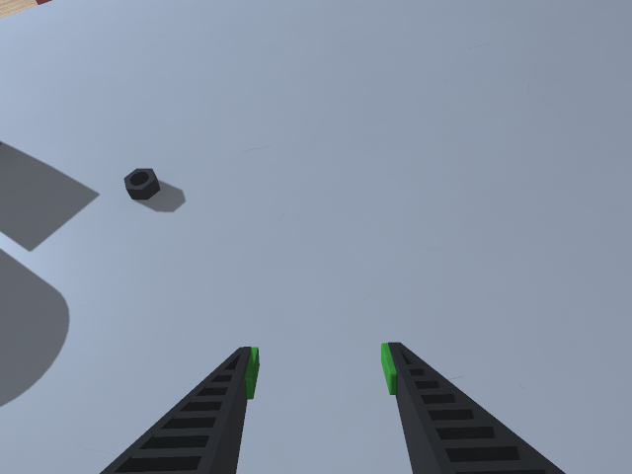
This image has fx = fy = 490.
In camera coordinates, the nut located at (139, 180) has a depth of 33 centimeters.
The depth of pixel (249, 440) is 21.9 centimeters.
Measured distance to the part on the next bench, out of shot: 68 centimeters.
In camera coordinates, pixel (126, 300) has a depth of 27.4 centimeters.
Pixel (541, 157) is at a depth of 30.7 centimeters.
